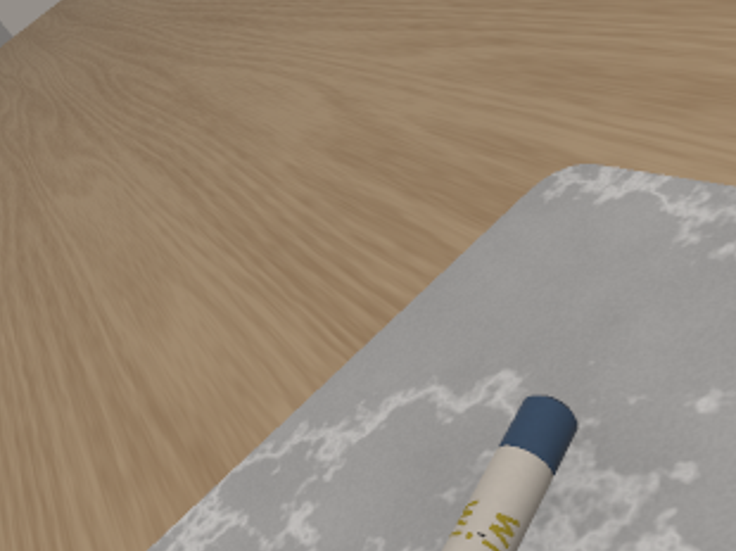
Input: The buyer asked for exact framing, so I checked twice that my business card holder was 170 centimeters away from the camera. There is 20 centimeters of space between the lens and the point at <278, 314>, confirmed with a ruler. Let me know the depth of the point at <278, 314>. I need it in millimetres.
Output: 200 millimeters
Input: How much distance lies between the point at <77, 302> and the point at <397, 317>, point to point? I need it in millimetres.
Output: about 135 millimeters
